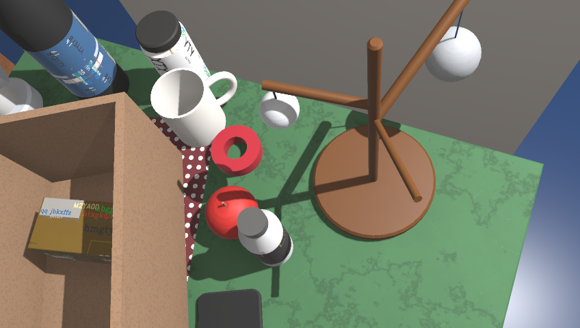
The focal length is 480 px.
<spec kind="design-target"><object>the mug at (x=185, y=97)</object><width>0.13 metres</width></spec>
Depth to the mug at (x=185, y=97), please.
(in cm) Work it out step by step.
Physical span ≈ 9.9 cm
Edge pixels: (151, 91), (224, 113)
Apparent span = √((224 - 151)² + (113 - 91)²) = 76 px
Depth = focal length × physical span / apparent span = 480 × 9.9 / 76 = 62.5 cm
